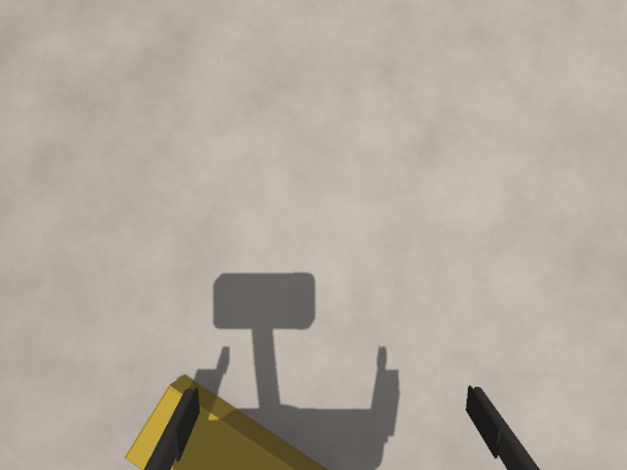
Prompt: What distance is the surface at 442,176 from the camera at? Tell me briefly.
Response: Somewhere near 27.3 cm.

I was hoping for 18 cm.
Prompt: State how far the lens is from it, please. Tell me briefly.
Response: Roughly 27.3 cm from the viewpoint.

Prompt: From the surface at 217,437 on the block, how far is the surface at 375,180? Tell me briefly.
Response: About 20.9 cm.

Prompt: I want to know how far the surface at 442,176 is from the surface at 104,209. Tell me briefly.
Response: Just about 26.4 cm.

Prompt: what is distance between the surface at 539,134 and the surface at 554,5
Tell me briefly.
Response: Close to 10.6 cm.

